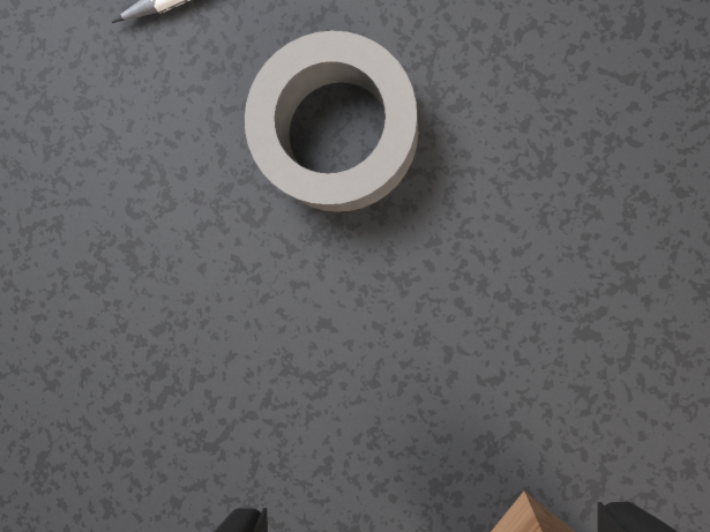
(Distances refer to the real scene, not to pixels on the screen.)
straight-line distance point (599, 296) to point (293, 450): 10.5cm
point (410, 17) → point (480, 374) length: 11.2cm
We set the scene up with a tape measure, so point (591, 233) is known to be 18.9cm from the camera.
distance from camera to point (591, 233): 18.9cm
